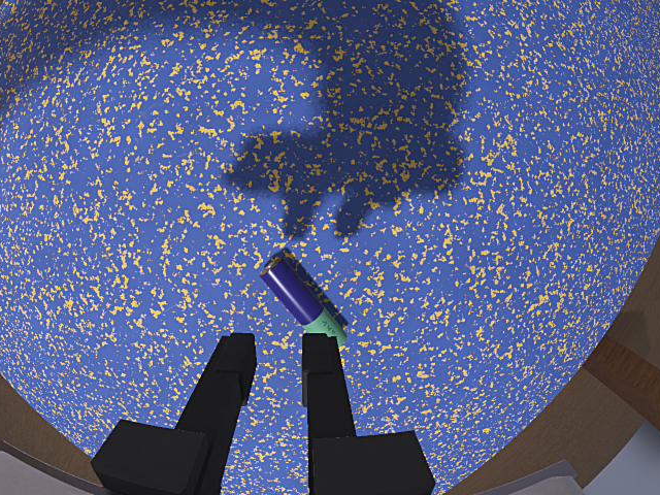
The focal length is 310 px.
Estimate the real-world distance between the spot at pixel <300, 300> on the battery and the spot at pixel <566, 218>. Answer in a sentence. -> The distance is about 8.6in.
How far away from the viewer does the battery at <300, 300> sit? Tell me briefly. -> Roughly 6.9in from the viewpoint.
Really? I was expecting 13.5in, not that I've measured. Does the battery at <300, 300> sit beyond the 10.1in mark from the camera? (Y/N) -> N
